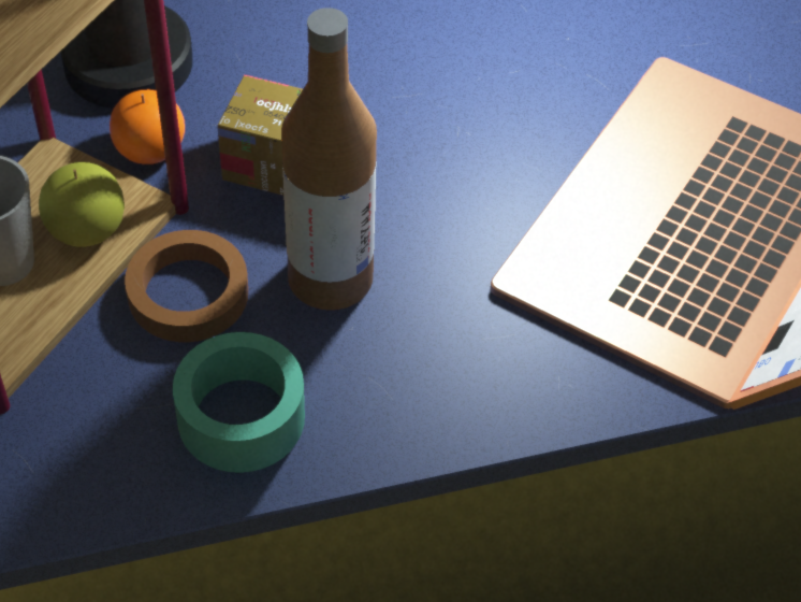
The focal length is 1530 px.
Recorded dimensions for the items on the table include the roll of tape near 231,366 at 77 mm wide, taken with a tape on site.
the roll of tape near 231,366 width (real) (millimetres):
77
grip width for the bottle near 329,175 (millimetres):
55
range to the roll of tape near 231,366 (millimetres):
962
